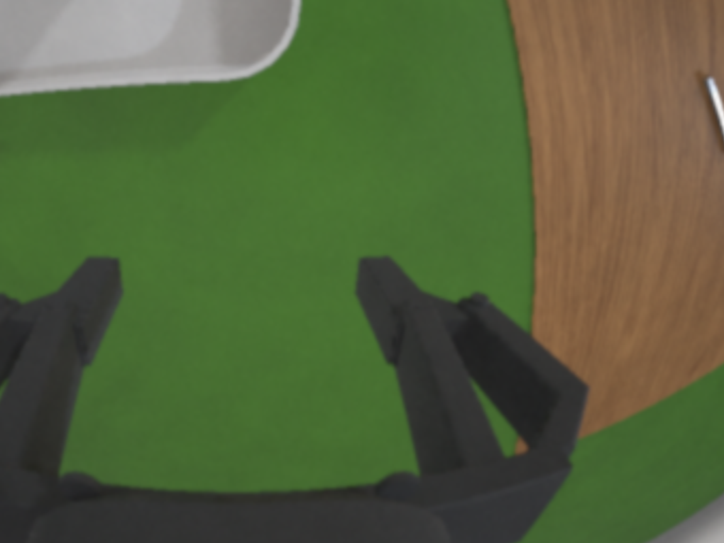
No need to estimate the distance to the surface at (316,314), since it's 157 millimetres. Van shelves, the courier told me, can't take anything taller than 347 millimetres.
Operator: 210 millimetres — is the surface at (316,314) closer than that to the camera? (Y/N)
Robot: Y.
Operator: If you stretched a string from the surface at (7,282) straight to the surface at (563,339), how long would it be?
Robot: About 230 millimetres.
